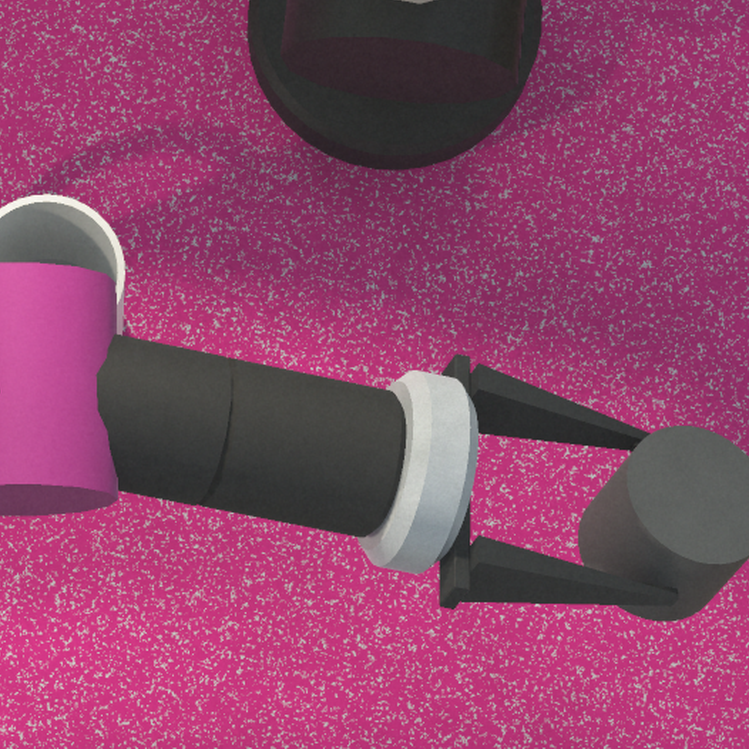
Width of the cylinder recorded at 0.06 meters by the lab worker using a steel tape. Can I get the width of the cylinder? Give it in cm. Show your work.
True size = 6.0 cm (as stated)
Answer: 6.0 cm
